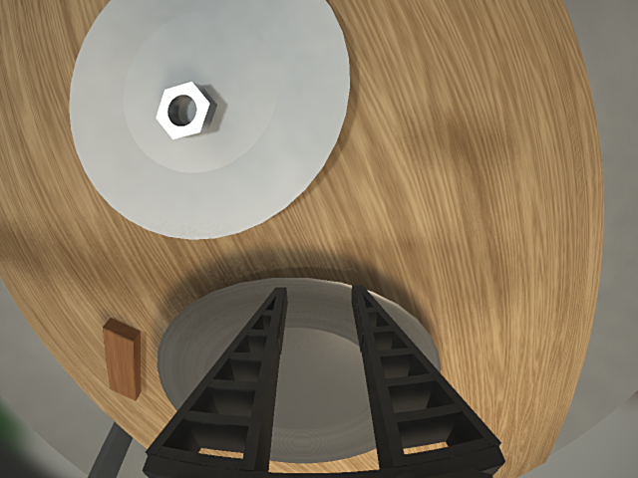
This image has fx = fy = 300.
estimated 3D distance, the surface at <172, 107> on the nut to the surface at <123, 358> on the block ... 234 millimeters.
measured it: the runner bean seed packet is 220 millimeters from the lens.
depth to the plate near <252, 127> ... 182 millimeters.
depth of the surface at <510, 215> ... 212 millimeters.
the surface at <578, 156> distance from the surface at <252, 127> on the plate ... 275 millimeters.
